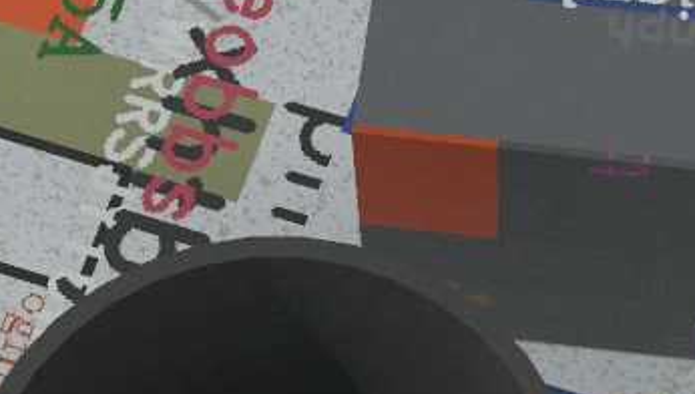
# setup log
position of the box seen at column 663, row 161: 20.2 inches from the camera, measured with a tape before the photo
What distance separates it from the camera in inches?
20.2
